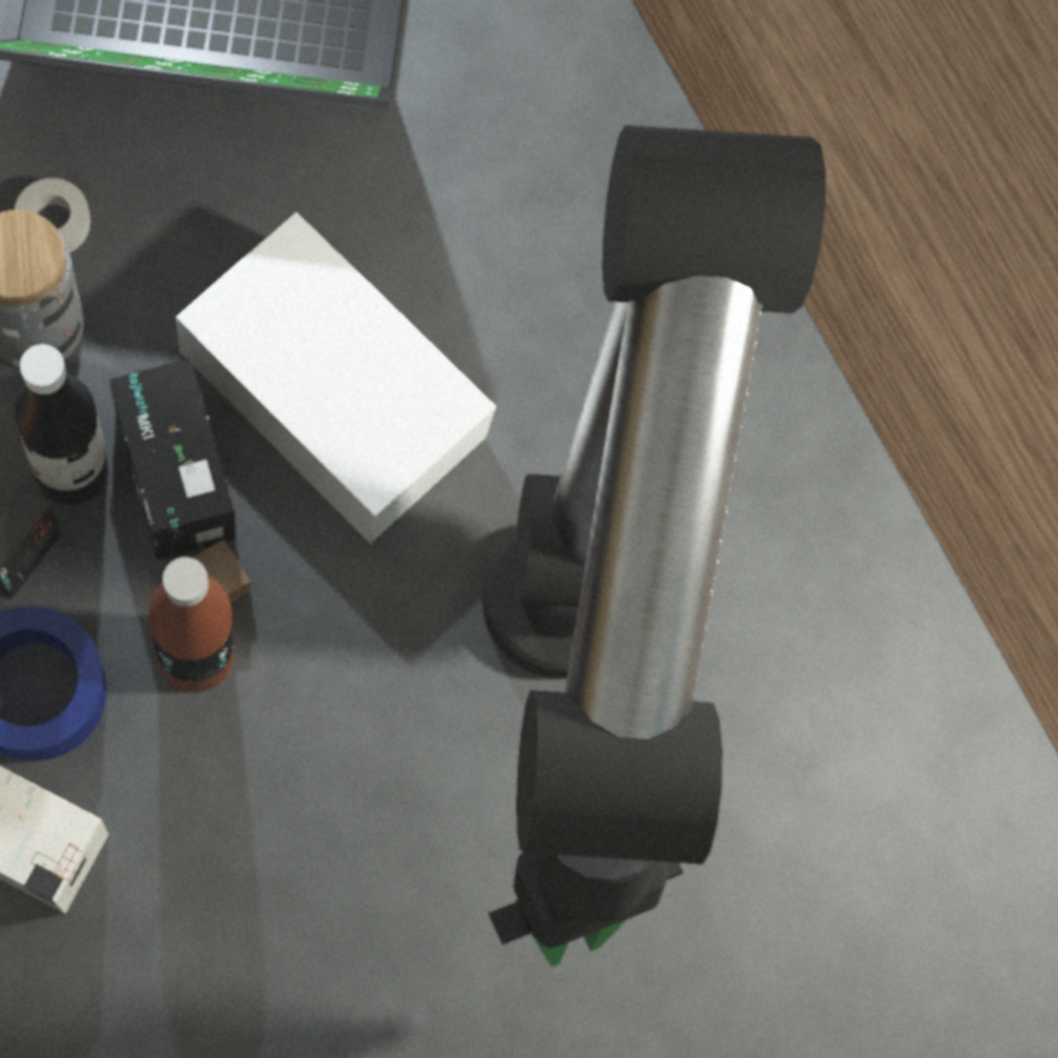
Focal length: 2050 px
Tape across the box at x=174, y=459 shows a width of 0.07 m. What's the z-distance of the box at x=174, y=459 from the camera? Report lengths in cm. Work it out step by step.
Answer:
True size = 7.0 cm (given)
Endpoints: (133, 470), (215, 447)
Size in the image = √((215 - 133)² + (470 - 447)²) = 85 px
Distance from the camera = focal length · true size / size in the image = 2050 · 7.0 / 85 = 168.8 cm
